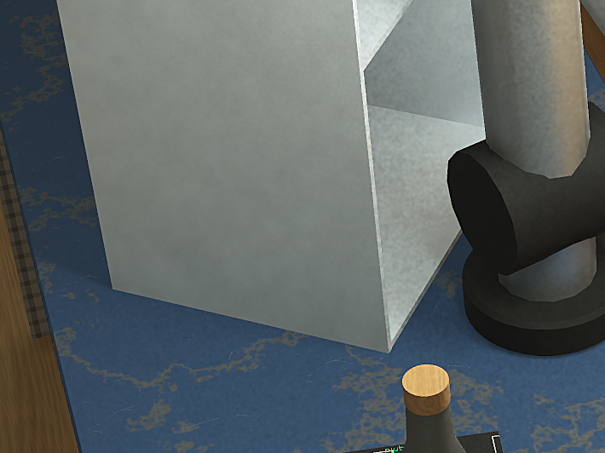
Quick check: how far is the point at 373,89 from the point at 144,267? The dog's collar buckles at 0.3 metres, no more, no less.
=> I get 0.3 metres.
